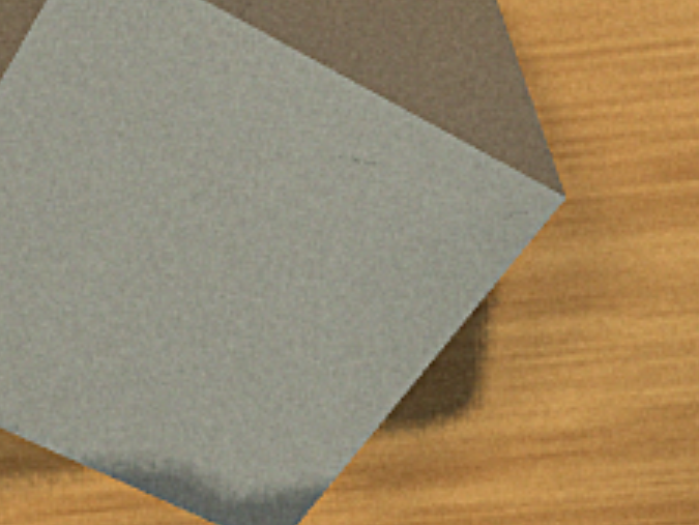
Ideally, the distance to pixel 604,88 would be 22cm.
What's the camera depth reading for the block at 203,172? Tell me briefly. Maybe 14.3cm.
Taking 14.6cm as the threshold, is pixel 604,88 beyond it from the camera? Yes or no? Yes
